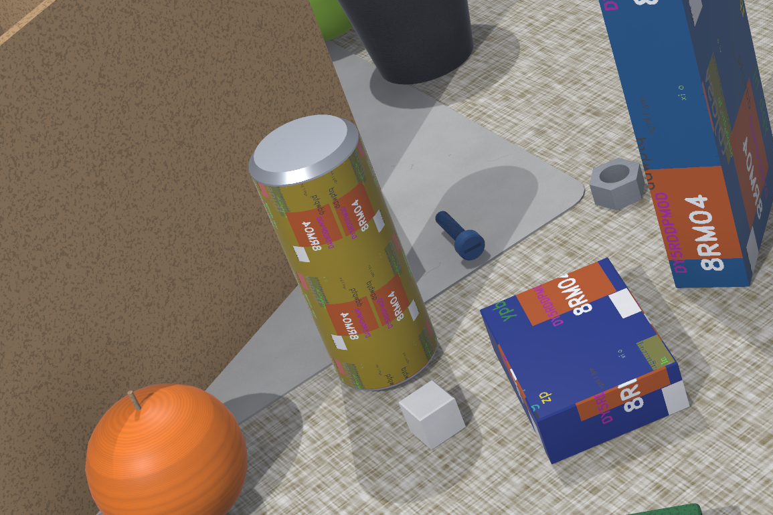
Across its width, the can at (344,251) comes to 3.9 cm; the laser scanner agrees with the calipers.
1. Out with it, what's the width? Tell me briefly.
3.9 cm
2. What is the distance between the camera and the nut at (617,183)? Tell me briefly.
Depth: 66.5 cm.
